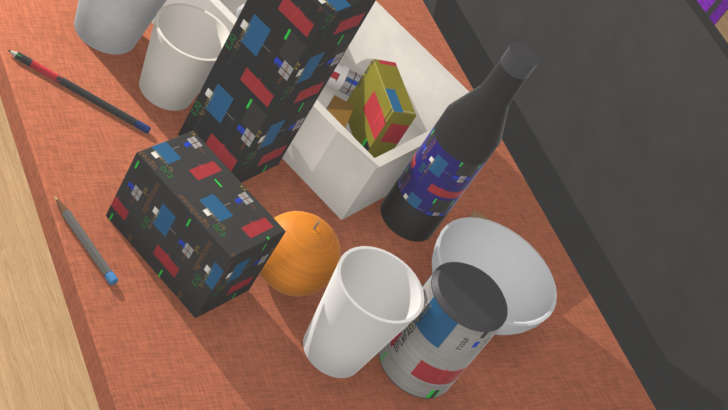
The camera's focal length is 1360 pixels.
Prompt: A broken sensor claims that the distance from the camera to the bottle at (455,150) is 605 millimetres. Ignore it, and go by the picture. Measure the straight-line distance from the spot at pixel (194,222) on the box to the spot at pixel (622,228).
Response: 677 millimetres

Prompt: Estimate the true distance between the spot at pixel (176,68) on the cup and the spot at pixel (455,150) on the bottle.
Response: 271 millimetres

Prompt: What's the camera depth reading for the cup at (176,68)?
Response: 1266 millimetres

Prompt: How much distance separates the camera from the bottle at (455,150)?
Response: 1263 millimetres

